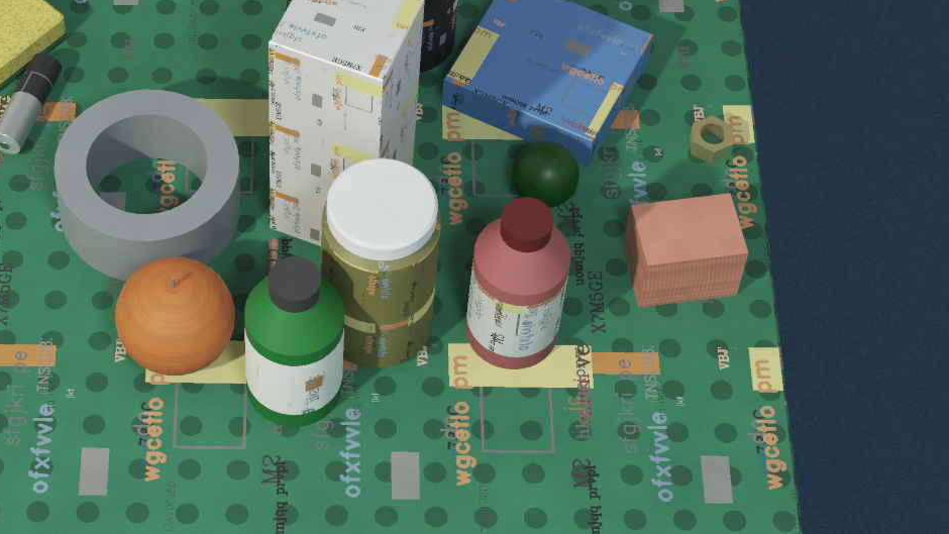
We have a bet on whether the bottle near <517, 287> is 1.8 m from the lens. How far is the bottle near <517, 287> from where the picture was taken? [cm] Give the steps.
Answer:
Physical size ≈ 5.5 cm
Edges: (472, 275), (564, 291)
Size in pixels = √((564 − 472)² + (291 − 275)²) = 93 px
Focal length ≈ 2470 px
Distance = focal length × physical size / size in pixels = 2470 × 5.5 / 93 = 146.1 cm
